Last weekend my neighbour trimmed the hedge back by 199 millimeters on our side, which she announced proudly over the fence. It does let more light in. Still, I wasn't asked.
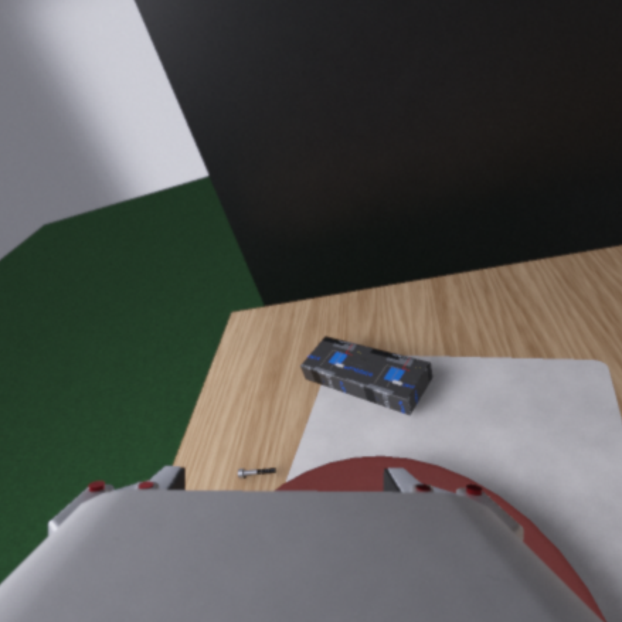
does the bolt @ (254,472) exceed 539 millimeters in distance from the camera No
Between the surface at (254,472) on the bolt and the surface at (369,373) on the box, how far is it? 136 millimeters
